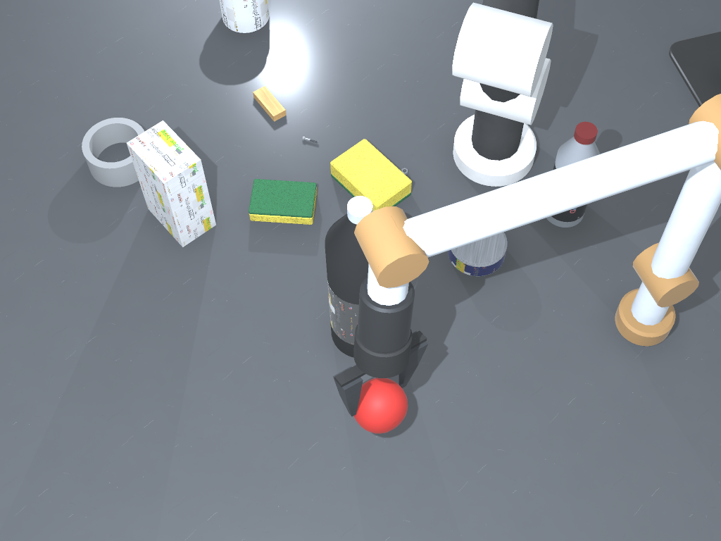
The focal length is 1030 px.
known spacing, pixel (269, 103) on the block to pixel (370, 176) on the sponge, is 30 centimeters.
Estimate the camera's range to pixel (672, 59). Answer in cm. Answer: 222 centimeters
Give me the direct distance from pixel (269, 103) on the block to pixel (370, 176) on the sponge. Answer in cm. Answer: 30 centimeters
